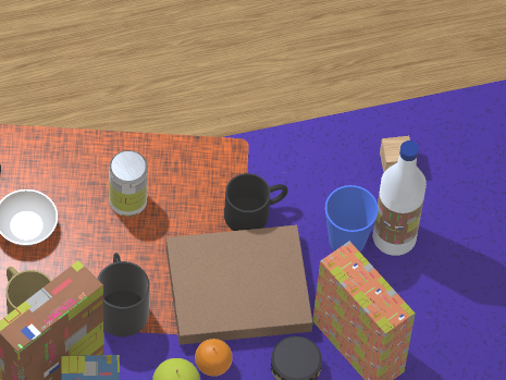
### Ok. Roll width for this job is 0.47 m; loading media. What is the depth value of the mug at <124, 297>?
5.23 m

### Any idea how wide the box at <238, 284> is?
0.23 m

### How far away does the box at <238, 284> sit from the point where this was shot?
5.21 m

